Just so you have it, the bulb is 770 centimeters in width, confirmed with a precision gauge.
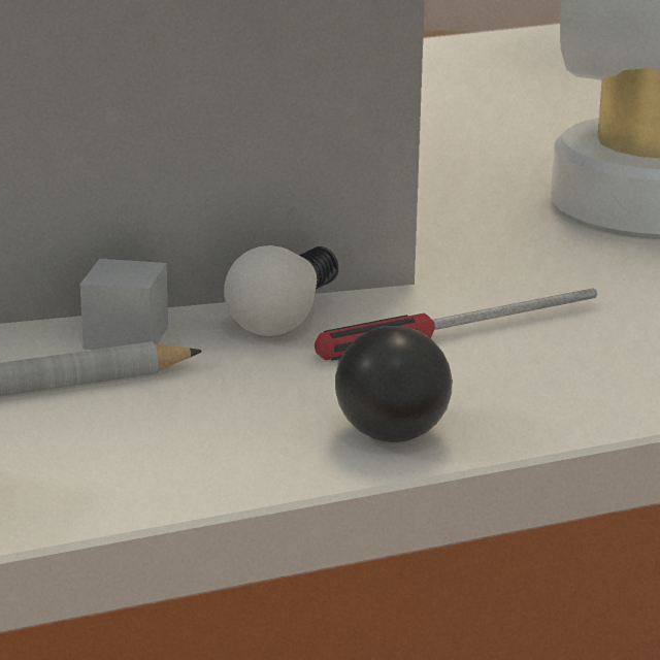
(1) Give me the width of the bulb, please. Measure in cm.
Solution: That 770 centimeters doesn't fit this picture. I'd estimate 3.8 centimeters.
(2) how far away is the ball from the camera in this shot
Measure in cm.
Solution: 60.7 centimeters
